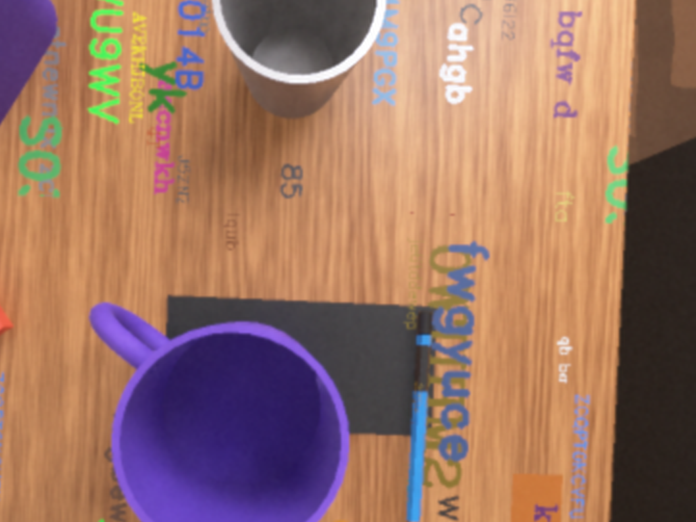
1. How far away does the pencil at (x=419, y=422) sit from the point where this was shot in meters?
About 0.316 m.
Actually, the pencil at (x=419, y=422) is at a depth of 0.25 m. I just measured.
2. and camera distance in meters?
0.25 m.
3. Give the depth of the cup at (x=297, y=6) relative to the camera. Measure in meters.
About 0.248 m.
